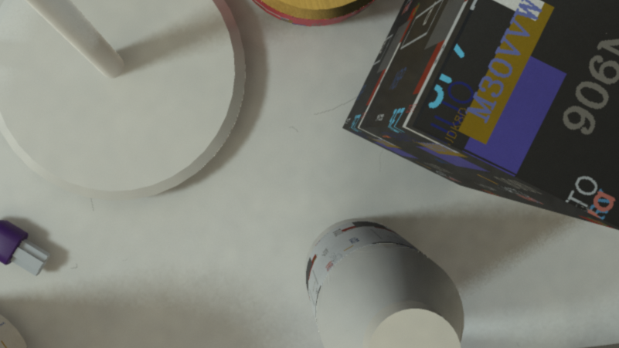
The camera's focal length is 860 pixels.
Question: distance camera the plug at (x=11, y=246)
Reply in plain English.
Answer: 41.6 cm from the camera.

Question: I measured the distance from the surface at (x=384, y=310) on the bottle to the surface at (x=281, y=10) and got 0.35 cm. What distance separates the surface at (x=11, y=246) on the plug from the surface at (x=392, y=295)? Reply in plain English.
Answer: 20.9 cm or so.

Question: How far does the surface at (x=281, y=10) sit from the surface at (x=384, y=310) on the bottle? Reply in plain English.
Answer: I think there's been a mix-up: it looks like 17 cm, not 0.35 cm.

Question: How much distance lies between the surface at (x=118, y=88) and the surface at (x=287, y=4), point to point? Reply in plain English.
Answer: About 9.1 cm, straight-line.

